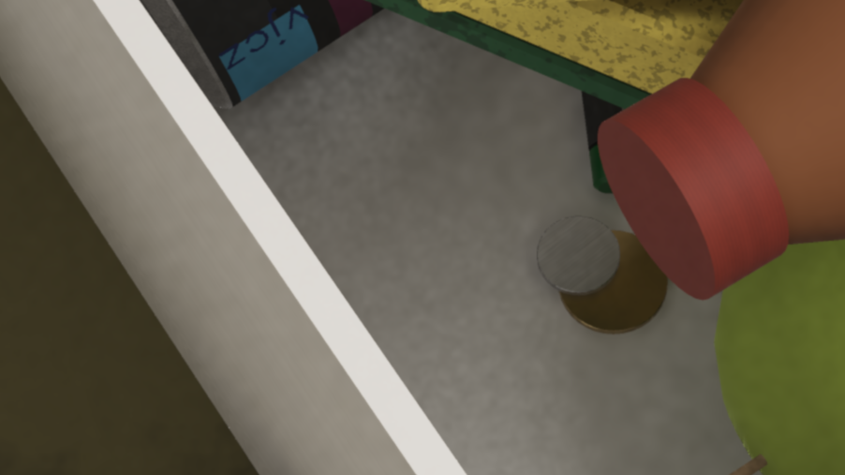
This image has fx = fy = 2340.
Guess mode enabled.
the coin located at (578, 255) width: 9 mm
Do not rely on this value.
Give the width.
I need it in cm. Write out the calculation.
Distance ≈ 52.4 cm
Edge pixels: (537, 255), (619, 255)
Size in pixels = 619 − 537 = 82 px
Actual size = distance × size in pixels / focal length = 52.4 × 82 / 2340 = 1.8 cm
